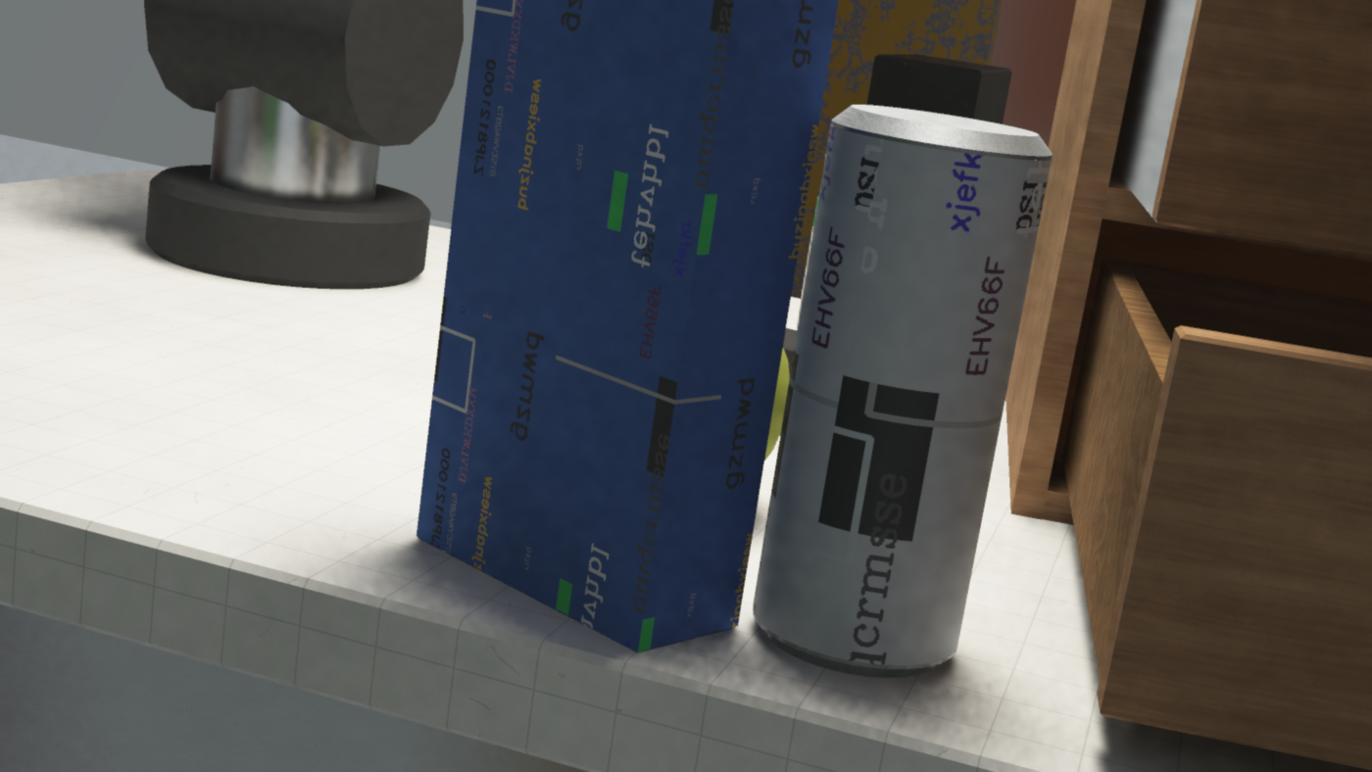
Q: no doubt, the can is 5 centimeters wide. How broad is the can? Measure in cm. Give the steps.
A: Physical span ≈ 5.0 cm (as stated)
No estimate is needed, so the answer is 5.0 cm.
